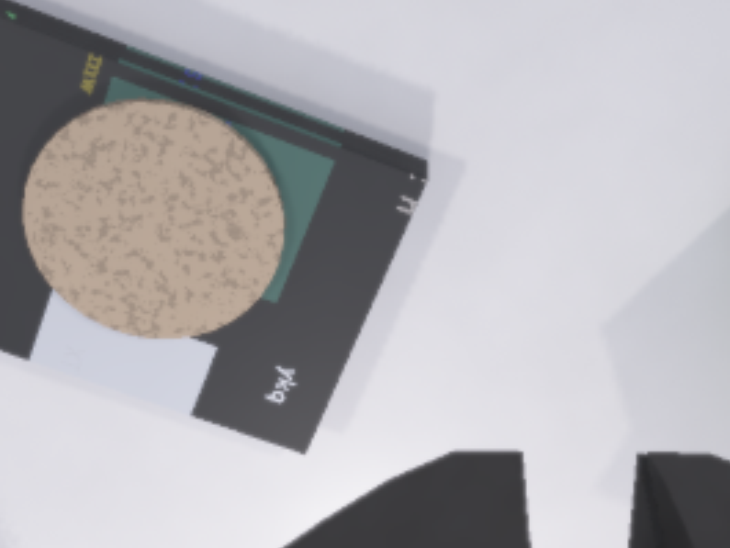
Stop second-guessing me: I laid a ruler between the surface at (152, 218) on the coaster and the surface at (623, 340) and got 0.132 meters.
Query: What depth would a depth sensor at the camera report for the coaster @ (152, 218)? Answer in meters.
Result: 0.35 meters
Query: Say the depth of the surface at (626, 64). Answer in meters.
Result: 0.342 meters
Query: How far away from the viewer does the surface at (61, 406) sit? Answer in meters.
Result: 0.394 meters
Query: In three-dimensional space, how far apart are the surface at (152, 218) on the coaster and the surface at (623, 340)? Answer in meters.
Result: 0.132 meters
